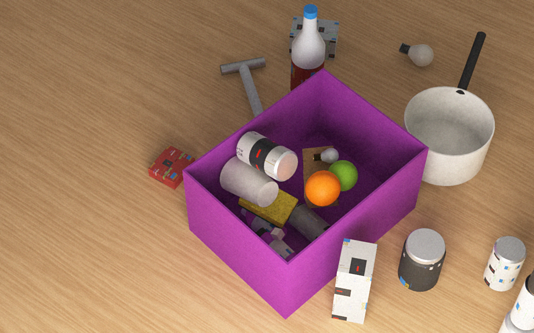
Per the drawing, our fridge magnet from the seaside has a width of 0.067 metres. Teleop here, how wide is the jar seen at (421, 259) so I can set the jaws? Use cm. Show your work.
Depth ≈ 189.2 cm
Edge pixels: (401, 254), (442, 265)
Span in pixels = √((442 - 401)² + (265 - 254)²) = 42 px
Focal length ≈ 940 px
Actual span = depth · span in pixels / focal length = 189.2 · 42 / 940 = 8.5 cm
